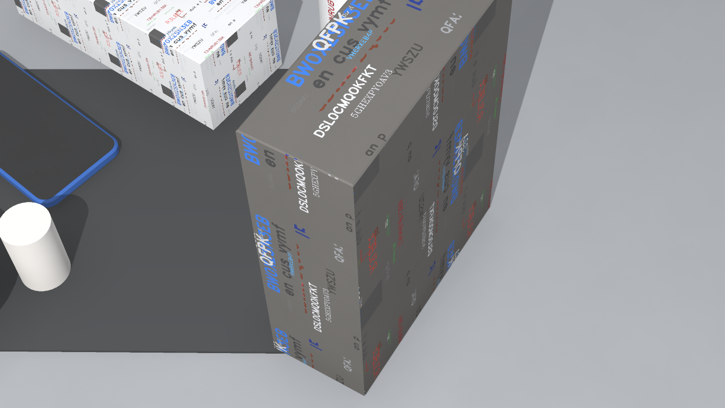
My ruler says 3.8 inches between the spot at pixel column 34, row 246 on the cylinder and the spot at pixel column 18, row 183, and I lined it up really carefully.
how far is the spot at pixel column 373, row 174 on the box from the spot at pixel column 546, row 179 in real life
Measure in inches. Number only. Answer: 11
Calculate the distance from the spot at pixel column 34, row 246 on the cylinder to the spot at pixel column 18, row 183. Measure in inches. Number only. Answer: 3.8
